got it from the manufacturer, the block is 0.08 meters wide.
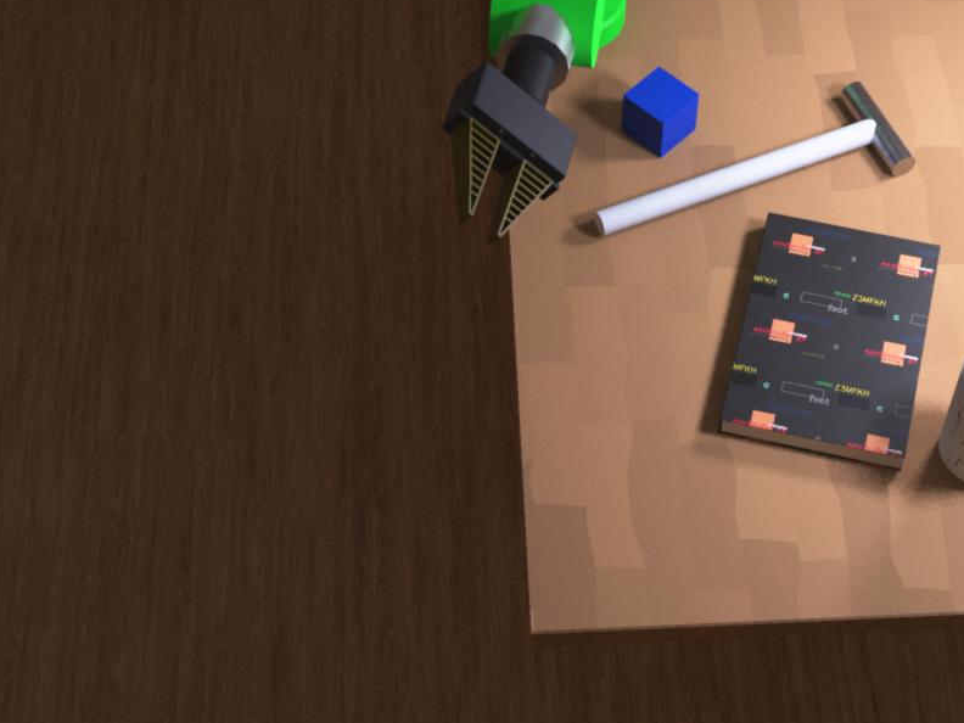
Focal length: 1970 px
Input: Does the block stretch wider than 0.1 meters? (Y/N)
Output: N
